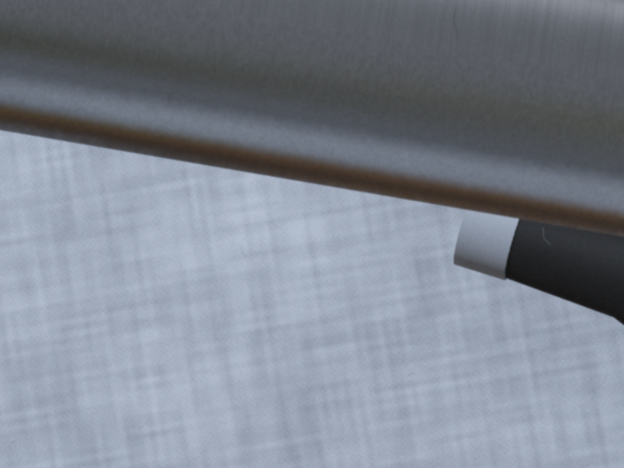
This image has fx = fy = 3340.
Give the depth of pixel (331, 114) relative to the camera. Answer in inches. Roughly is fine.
I'd estimate 29 inches.
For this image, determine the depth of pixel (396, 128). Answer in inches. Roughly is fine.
The depth is 29 inches.
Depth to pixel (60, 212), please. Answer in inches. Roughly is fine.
The camera is 51 inches from pixel (60, 212).
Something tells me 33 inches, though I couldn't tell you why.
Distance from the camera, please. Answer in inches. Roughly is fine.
The camera is 51 inches from pixel (60, 212).
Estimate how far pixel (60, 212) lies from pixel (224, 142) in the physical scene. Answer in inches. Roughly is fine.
Just about 22 inches.
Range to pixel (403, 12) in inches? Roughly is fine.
I'd say 29 inches.
